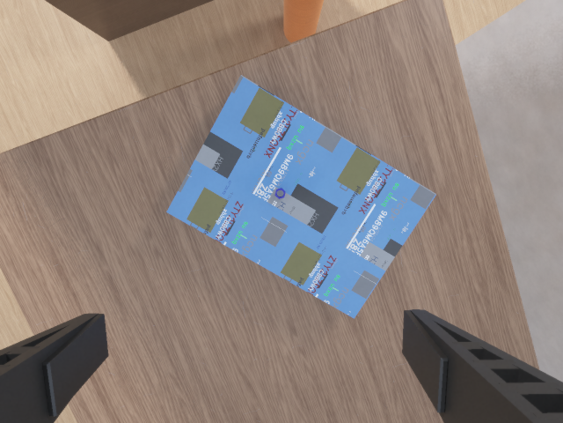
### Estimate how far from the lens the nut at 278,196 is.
35.2 centimetres

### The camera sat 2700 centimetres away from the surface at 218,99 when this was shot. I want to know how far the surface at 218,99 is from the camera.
Roughly 37 centimetres. The 2700 centimetres figure must have the wrong number or unit.

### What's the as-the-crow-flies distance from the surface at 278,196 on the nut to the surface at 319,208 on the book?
4.3 centimetres

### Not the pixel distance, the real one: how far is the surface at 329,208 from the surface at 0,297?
123.1 centimetres

